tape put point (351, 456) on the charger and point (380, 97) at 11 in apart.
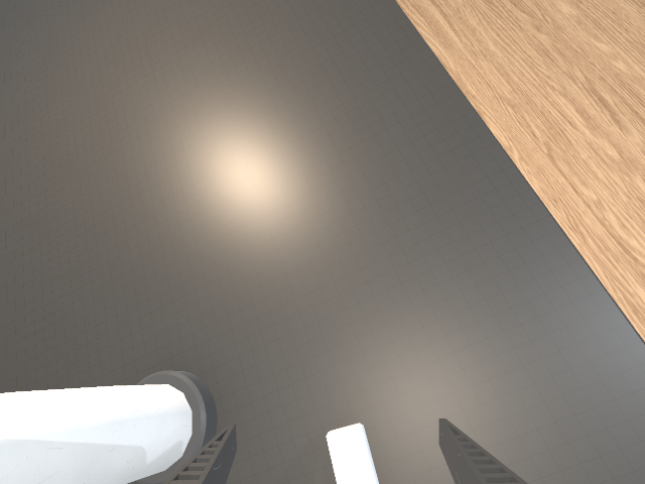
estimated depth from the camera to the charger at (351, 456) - 9.2 in
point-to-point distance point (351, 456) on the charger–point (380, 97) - 11 in
